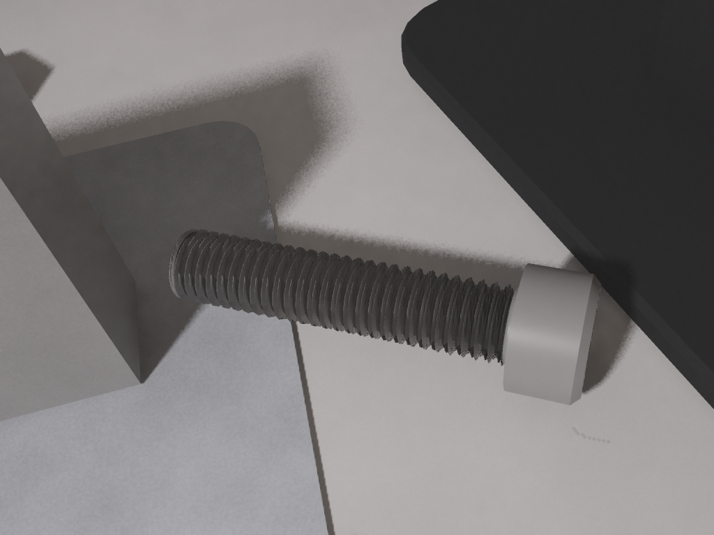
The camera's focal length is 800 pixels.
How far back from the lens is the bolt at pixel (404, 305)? 7.5 inches.
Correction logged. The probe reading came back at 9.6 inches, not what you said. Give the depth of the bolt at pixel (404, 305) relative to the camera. 9.6 inches.
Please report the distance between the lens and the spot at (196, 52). 15.5 inches.
